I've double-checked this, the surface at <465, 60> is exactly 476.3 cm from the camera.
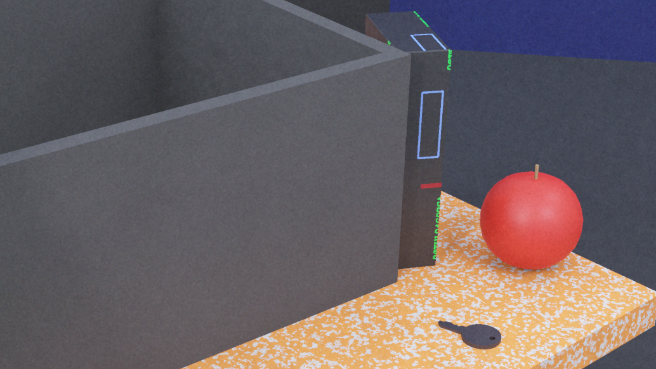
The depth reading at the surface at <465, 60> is 476.3 cm.
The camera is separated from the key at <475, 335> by 114.7 cm.
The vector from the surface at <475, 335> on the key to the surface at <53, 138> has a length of 53.8 cm.
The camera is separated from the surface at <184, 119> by 99.6 cm.
